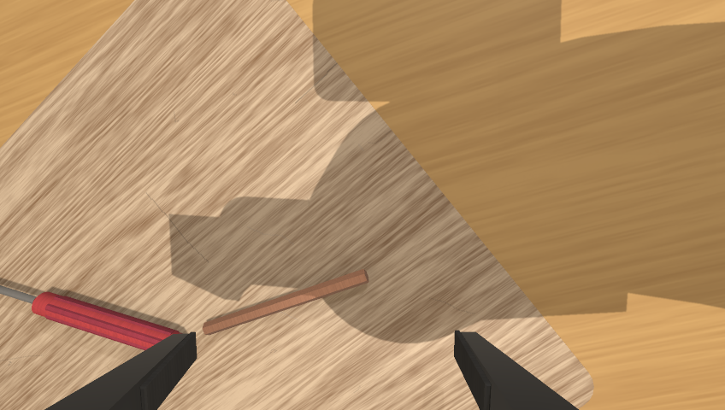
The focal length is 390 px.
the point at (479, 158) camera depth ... 15 centimeters
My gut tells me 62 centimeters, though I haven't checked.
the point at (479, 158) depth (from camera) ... 15 centimeters
